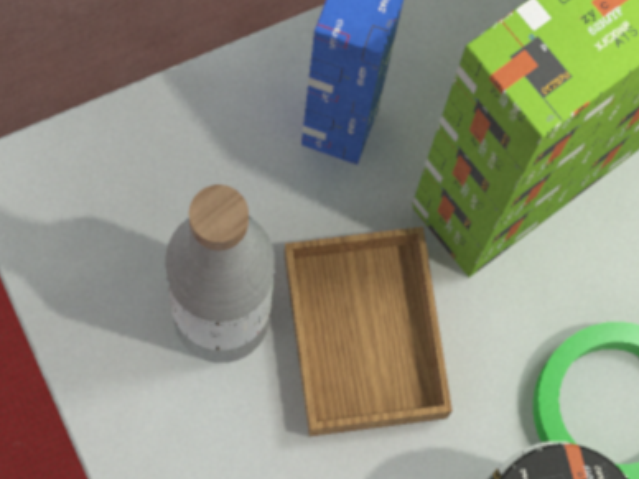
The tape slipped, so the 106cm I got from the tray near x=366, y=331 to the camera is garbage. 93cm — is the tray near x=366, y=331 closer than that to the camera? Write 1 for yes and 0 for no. 0
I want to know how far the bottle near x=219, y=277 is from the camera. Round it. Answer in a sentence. The camera is 96cm from the bottle near x=219, y=277.
